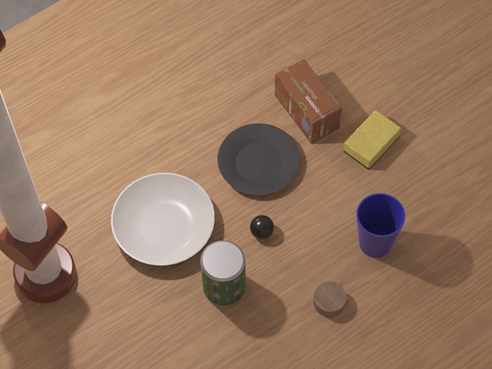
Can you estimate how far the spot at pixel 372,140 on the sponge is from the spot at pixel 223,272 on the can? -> ~0.4 meters
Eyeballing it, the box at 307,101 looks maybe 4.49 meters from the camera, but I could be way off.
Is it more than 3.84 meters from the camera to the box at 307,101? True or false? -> false
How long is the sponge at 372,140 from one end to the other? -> ~0.1 meters
